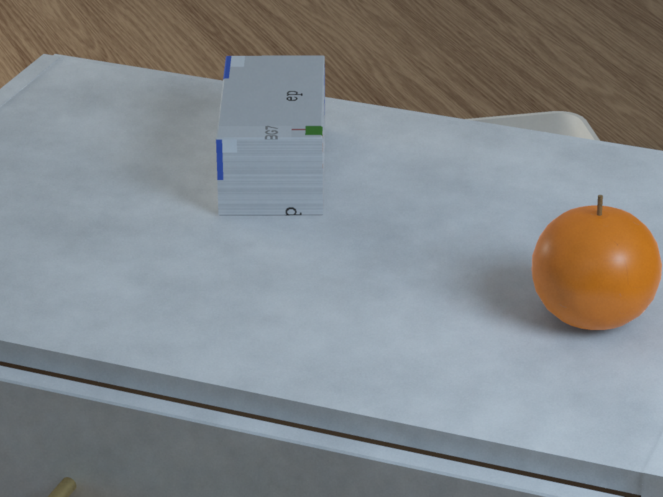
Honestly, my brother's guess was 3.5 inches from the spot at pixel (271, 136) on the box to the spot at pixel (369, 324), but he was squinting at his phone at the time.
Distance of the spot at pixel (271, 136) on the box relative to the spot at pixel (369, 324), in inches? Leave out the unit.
5.3

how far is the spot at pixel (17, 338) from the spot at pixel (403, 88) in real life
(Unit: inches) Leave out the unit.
47.1

